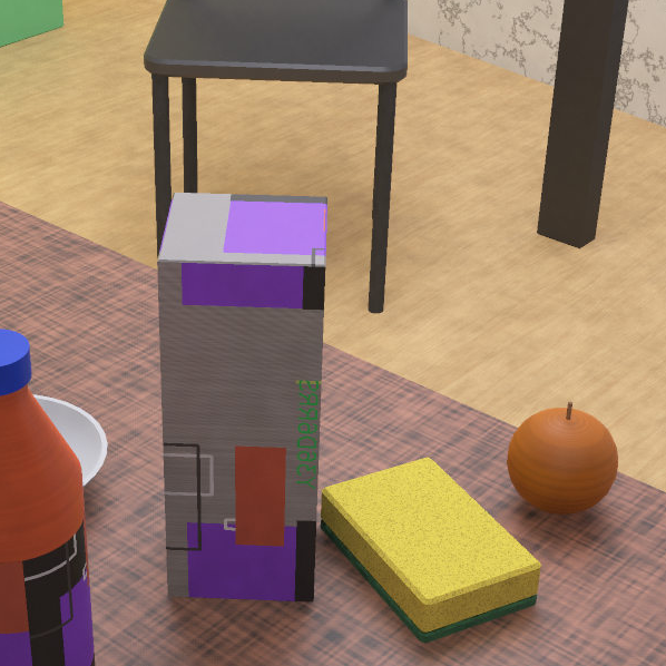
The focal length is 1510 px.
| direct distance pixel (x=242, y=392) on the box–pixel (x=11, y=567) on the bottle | 15.1 cm |
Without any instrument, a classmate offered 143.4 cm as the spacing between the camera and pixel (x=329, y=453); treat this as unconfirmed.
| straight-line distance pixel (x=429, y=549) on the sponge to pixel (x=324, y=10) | 208.9 cm |
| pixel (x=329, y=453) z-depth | 87.7 cm |
